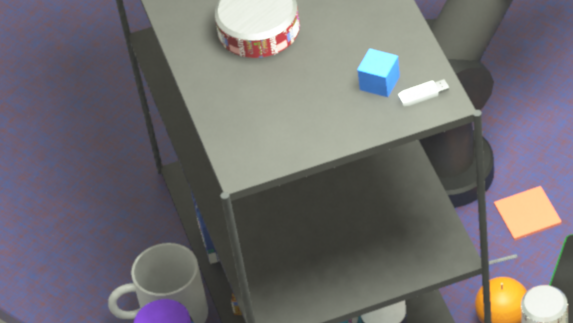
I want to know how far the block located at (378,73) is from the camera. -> 1.96 m
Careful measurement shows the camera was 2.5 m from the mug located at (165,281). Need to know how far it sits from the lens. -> 2.5 m
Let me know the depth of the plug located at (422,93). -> 1.98 m
